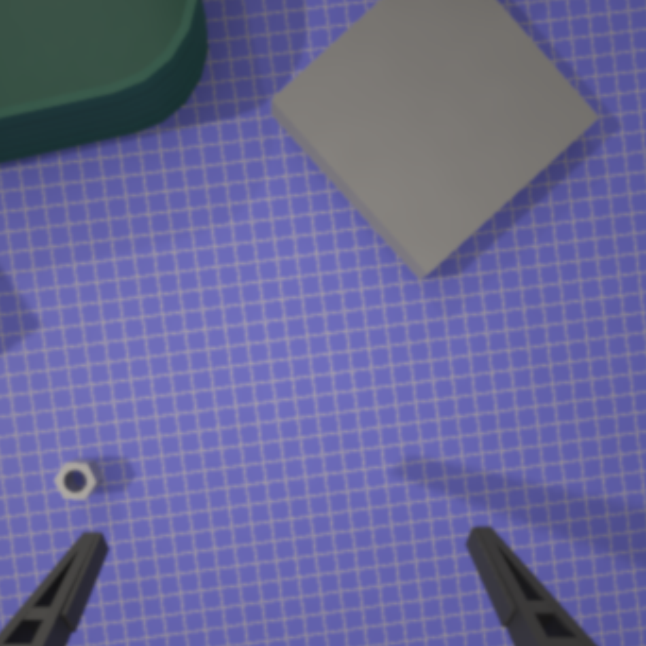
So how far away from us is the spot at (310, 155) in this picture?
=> 195 mm
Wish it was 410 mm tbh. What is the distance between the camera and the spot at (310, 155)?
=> 195 mm
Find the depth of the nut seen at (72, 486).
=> 156 mm
